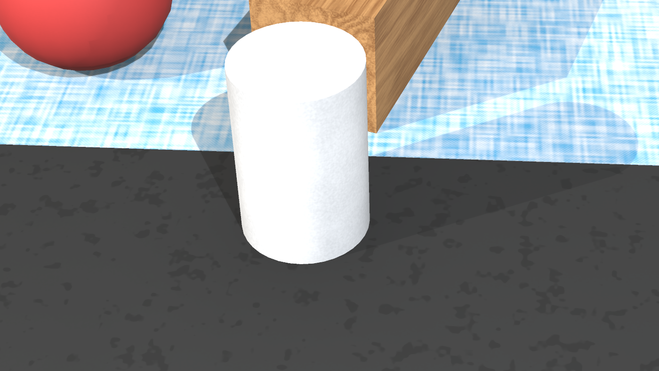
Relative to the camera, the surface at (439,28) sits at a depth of 0.46 m.
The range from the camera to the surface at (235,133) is 0.357 m.
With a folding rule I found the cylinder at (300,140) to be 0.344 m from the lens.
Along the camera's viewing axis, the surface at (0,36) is 0.47 m out.
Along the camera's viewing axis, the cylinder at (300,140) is 0.344 m out.
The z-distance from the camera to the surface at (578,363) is 0.341 m.
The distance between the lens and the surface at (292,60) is 0.351 m.
